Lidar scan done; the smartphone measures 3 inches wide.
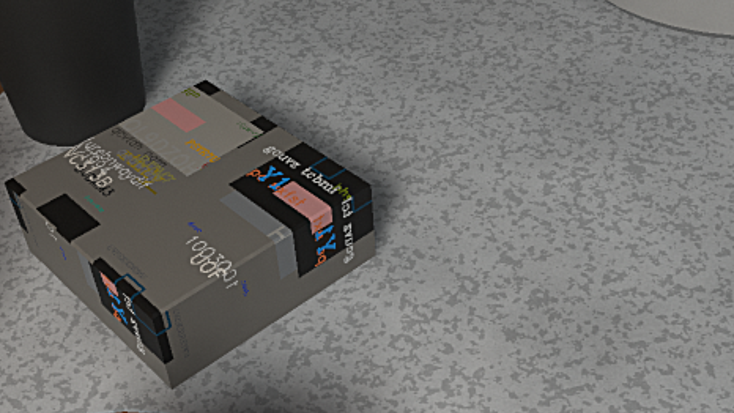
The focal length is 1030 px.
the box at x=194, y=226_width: 3.2 inches
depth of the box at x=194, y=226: 11.2 inches
